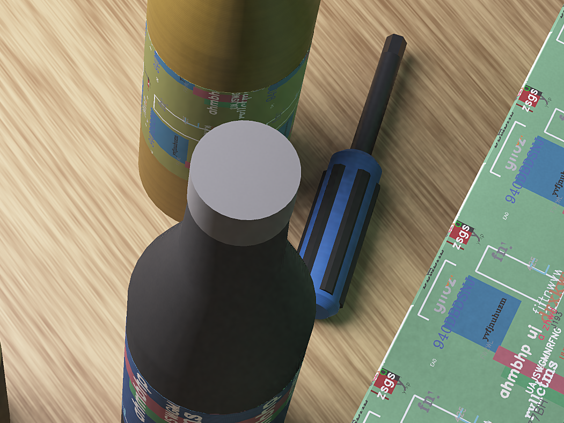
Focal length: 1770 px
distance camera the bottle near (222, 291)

512 millimetres

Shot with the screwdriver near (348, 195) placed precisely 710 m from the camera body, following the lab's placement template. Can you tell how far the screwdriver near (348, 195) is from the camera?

That 710 m doesn't fit this picture. I'd estimate 709 millimetres.

